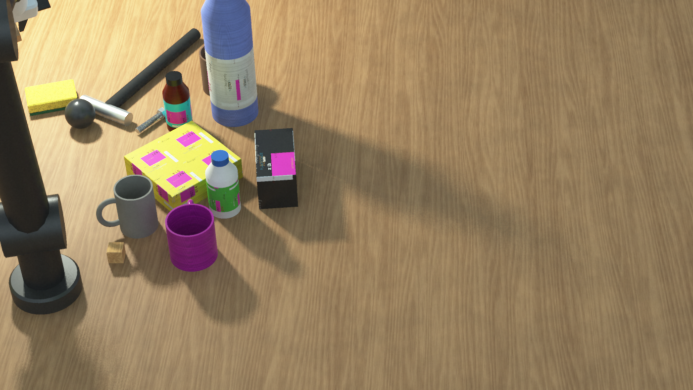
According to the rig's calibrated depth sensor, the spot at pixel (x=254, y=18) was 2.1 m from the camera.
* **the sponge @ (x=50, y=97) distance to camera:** 1.93 m.
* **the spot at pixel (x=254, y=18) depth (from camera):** 2.1 m.
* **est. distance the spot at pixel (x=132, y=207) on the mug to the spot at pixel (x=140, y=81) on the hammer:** 0.32 m.
